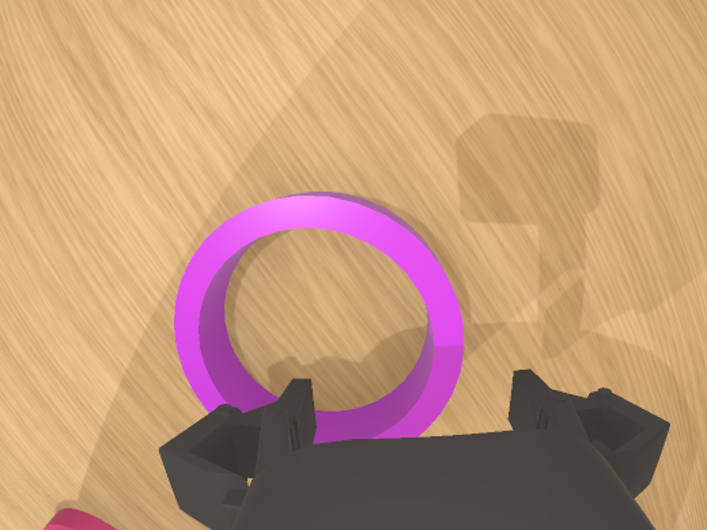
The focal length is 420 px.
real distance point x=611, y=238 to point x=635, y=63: 6.9 cm
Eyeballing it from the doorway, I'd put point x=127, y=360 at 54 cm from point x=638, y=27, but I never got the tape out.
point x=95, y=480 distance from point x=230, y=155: 19.6 cm
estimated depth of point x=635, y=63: 11.8 cm
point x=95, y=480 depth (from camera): 18.4 cm
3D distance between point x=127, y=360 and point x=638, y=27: 25.1 cm
